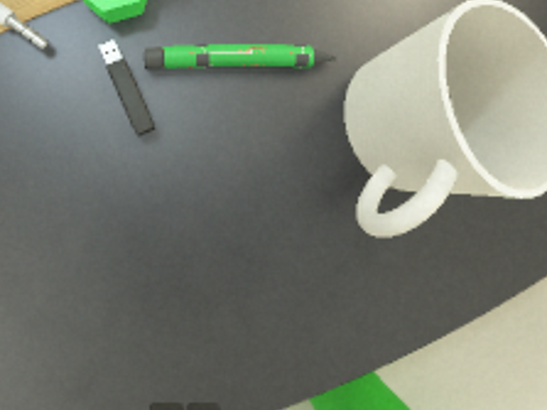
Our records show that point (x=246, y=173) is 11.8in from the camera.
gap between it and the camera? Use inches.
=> That's 11.8in.
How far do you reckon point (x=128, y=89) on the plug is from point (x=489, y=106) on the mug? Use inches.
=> I get 10.4in.
